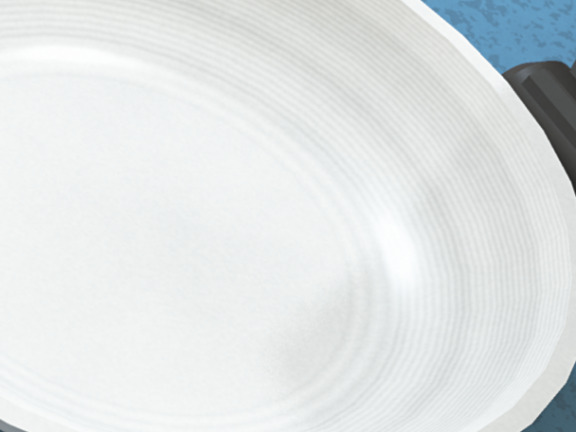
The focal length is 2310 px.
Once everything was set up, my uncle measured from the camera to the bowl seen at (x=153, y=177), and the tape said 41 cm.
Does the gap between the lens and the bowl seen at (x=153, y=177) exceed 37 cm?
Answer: yep
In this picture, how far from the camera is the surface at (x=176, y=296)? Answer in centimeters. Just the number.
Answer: 39
